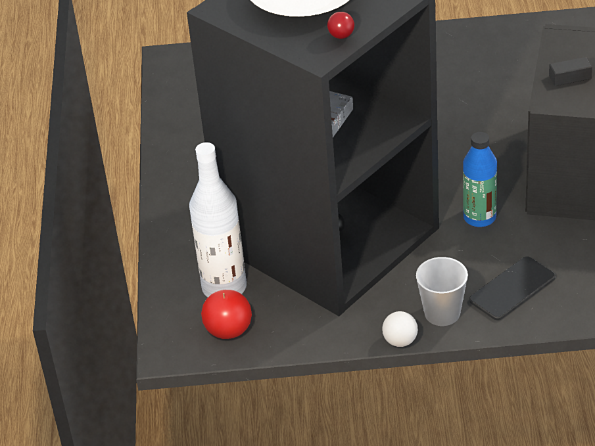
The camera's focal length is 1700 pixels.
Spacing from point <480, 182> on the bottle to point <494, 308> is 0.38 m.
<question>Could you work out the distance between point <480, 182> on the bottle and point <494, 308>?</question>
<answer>0.38 m.</answer>
